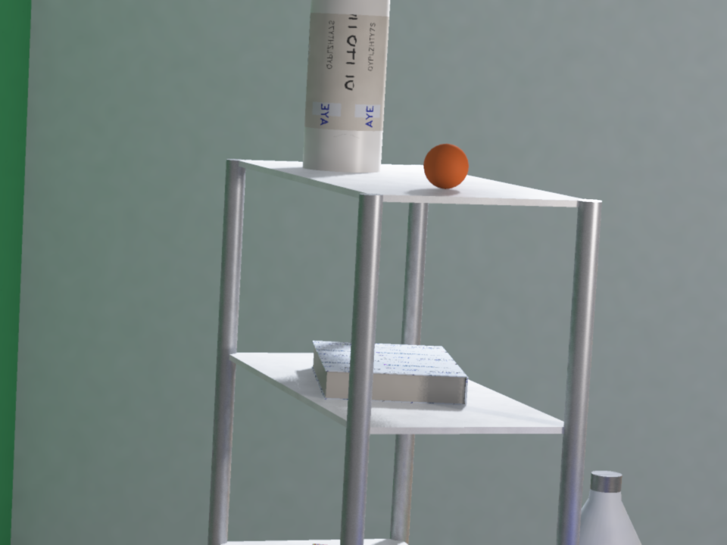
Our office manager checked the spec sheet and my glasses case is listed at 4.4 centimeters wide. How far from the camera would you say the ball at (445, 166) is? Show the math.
Real span ≈ 3.9 cm
Opposite edges: (423, 166), (468, 166)
Apparent span = 468 − 423 = 45 px
Focal length ≈ 2230 px
Distance from the camera = focal length × real span / apparent span = 2230 × 3.9 / 45 = 193.3 cm
